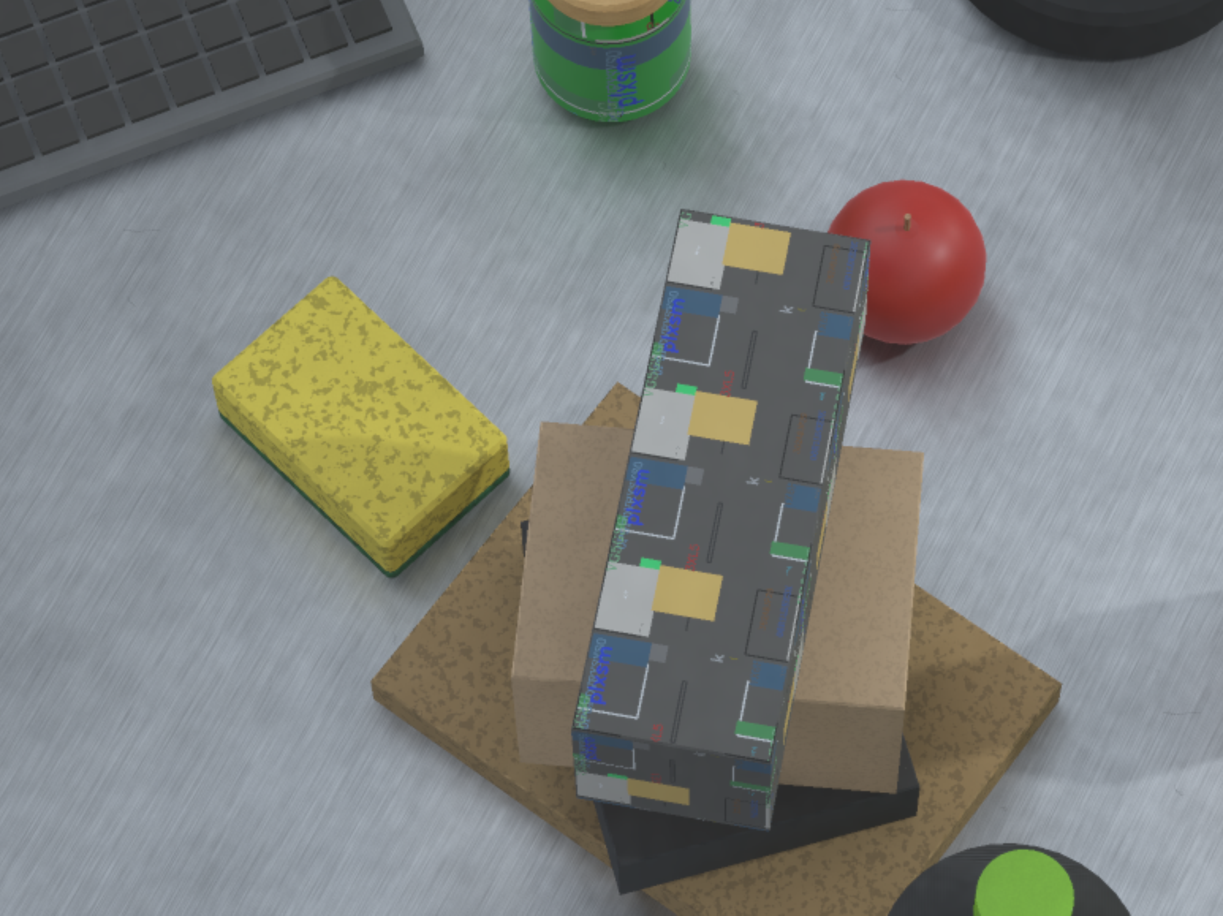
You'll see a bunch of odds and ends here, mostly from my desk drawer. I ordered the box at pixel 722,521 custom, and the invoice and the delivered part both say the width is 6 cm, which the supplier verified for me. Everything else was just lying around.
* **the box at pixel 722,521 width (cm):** 6
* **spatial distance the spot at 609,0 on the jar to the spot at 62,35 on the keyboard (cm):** 20
